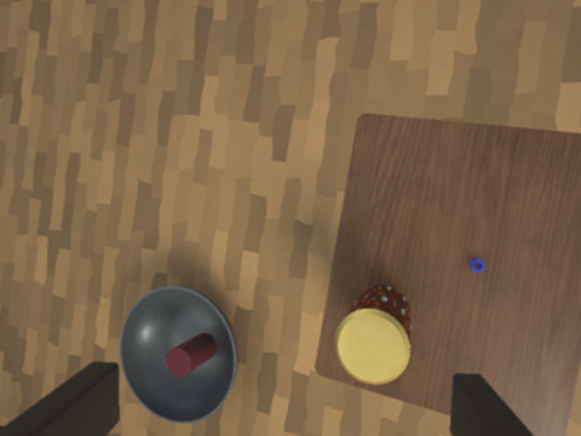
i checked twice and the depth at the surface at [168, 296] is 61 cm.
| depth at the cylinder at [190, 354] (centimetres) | 54 |
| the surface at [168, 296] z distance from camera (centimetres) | 61 |
